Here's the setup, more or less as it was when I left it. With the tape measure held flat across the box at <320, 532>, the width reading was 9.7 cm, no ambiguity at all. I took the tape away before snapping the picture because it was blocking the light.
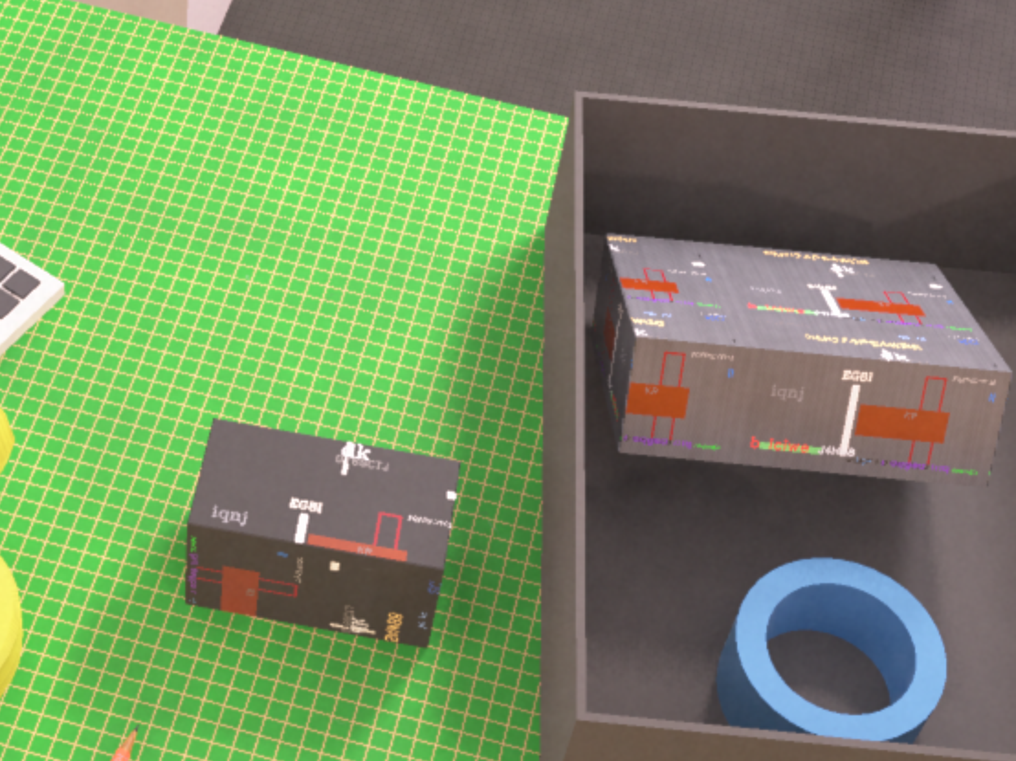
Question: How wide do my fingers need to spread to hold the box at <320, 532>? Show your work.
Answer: Actual size ≈ 9.7 cm (from the question)
There's nothing to calculate: the width is 9.7 cm.
